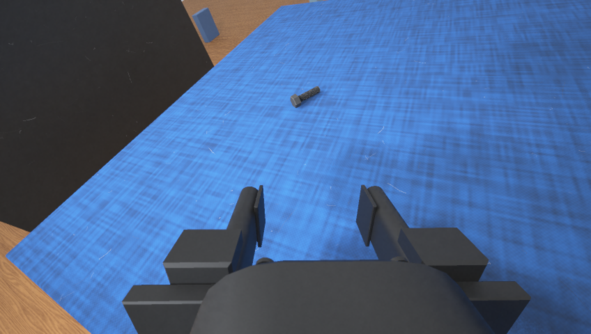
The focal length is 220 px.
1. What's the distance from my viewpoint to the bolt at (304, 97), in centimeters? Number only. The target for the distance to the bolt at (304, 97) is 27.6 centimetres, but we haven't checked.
24.9
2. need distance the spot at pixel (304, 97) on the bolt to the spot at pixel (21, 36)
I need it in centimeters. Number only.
51.8
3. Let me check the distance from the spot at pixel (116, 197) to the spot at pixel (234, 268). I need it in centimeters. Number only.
22
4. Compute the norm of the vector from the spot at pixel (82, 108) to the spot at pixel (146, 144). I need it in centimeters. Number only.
35
